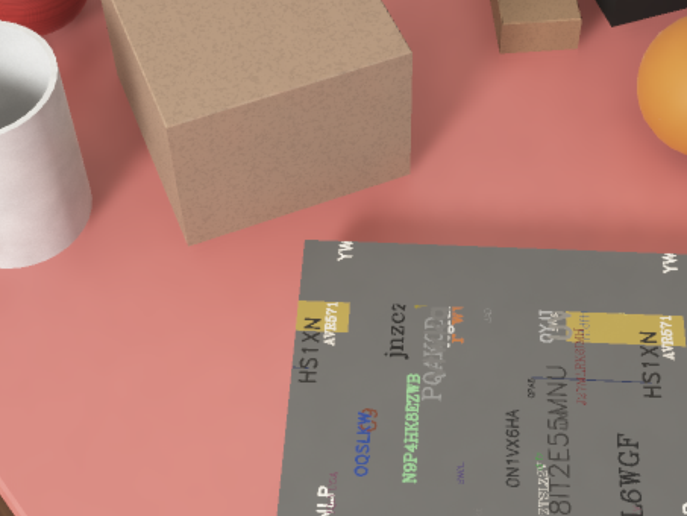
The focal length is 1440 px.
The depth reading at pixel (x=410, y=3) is 81.6 cm.
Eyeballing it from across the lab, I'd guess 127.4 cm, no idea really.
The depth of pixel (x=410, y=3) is 81.6 cm.
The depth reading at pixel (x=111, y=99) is 77.9 cm.
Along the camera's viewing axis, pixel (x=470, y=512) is 60.5 cm out.
